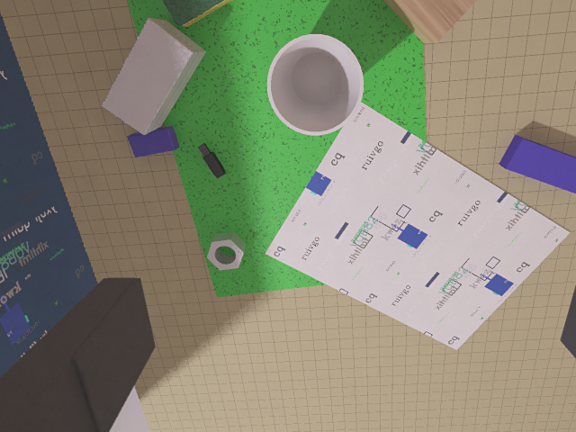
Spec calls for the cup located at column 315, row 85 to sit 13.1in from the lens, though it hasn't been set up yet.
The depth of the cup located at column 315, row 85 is 15.3in.
